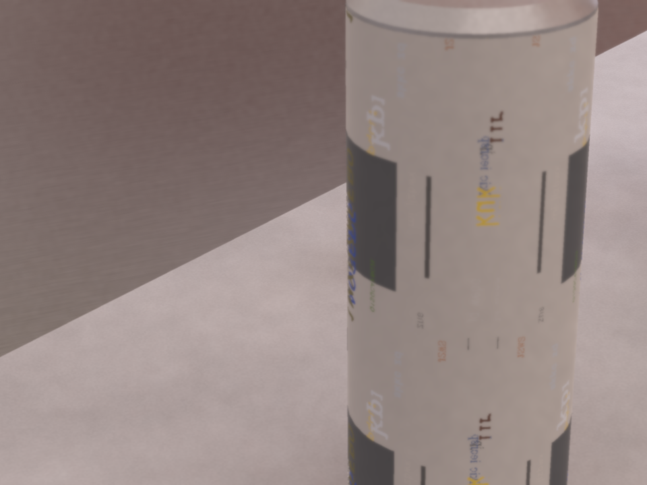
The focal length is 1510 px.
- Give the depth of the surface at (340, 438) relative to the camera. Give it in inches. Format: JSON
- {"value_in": 15.9}
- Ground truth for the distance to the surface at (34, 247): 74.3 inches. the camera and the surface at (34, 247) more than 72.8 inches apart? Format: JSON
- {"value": true}
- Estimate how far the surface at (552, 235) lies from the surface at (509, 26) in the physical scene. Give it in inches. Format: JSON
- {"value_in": 2}
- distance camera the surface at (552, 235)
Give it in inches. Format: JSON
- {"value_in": 13}
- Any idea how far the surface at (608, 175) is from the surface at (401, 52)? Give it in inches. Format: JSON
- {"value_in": 11.9}
